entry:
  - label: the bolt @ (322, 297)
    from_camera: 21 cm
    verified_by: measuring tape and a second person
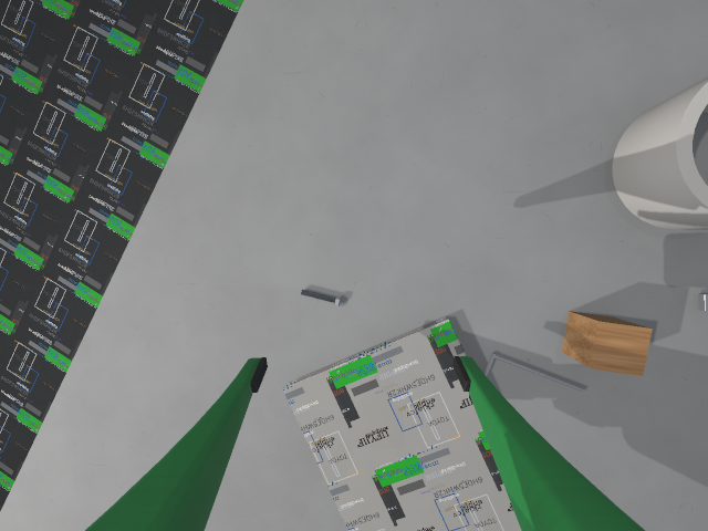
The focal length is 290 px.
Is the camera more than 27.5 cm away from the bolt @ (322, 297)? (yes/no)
No.
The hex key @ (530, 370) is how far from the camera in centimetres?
19.9 cm.
